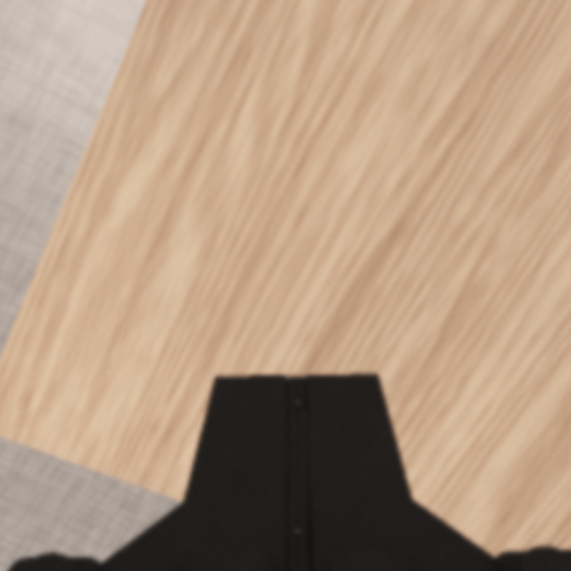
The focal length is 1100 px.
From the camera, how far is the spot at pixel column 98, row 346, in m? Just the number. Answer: 0.339
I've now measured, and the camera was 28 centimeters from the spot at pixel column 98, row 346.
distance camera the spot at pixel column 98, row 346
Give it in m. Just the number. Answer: 0.28
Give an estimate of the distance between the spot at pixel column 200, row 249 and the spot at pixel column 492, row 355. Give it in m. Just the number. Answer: 0.077
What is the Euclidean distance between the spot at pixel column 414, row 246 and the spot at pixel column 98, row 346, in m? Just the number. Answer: 0.084
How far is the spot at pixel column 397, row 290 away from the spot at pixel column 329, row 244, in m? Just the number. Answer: 0.021
